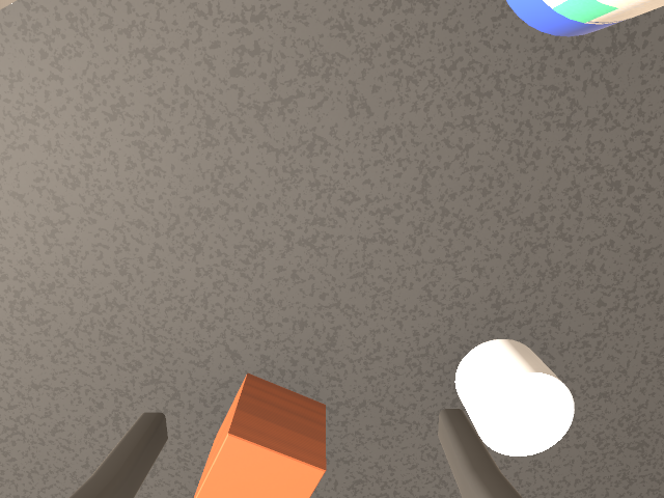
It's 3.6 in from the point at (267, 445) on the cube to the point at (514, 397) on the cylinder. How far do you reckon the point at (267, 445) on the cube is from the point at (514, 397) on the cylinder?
3.6 in.

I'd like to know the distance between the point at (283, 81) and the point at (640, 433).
Approx. 8.7 in.

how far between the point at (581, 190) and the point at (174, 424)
Approx. 7.7 in.

